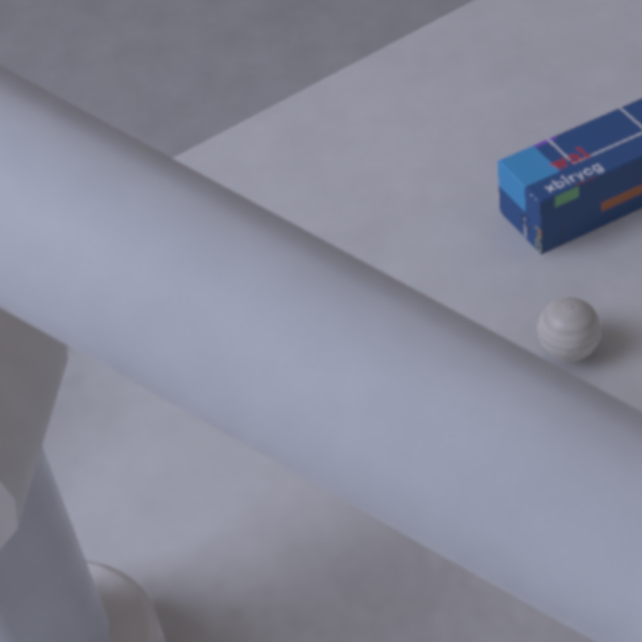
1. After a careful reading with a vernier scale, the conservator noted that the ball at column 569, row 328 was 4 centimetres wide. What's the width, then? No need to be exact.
4 centimetres wide.
